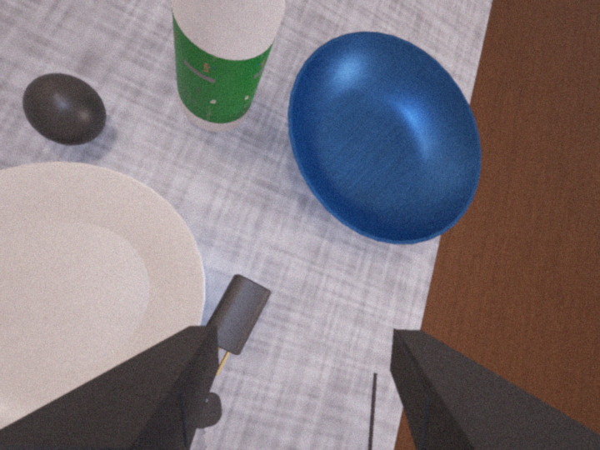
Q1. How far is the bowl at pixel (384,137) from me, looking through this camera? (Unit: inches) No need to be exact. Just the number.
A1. 12

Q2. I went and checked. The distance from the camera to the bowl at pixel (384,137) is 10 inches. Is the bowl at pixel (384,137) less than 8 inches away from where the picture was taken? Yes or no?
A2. no

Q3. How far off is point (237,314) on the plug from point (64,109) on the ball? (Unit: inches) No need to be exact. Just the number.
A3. 5

